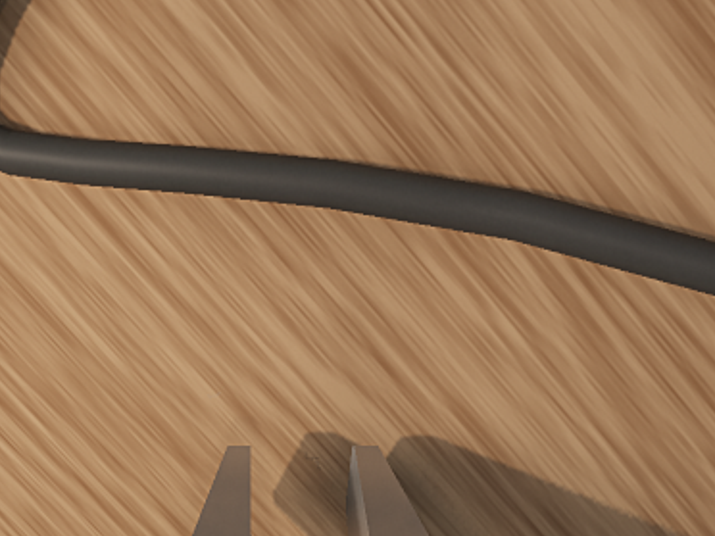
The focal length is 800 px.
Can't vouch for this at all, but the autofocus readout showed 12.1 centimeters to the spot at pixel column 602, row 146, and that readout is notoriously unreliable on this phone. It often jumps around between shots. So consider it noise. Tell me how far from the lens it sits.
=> Approx. 11.3 centimeters
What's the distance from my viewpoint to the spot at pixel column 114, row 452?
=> Approx. 12.9 centimeters
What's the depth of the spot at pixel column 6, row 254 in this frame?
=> Approx. 12.2 centimeters
